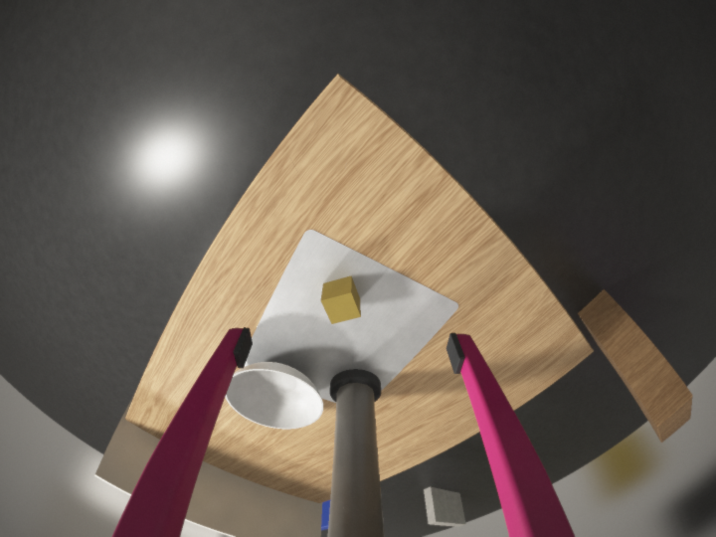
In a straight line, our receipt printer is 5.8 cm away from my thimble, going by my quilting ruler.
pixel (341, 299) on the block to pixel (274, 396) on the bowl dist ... 28.5 cm
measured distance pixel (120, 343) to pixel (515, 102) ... 245 cm
